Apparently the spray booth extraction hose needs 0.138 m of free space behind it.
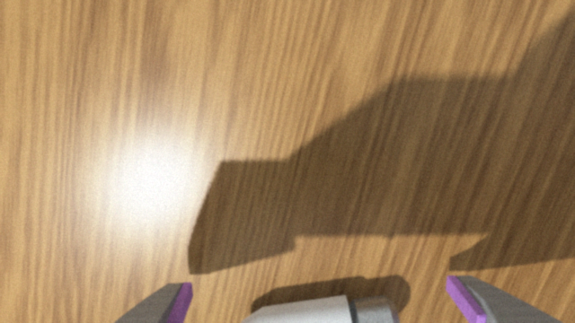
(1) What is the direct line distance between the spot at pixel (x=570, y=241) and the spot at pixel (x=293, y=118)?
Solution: 0.096 m
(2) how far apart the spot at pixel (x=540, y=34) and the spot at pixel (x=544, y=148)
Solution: 0.032 m
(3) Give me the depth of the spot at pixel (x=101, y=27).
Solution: 0.098 m
